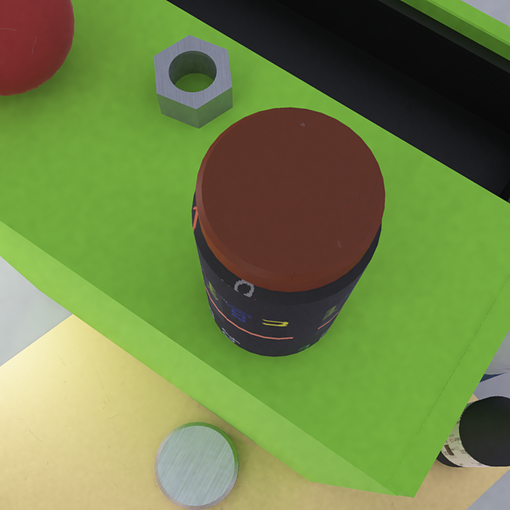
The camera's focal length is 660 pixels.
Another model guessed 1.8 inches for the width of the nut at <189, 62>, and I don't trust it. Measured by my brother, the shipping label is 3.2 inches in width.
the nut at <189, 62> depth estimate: 13.9 inches.
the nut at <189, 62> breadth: 1.5 inches.
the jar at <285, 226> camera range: 7.9 inches.
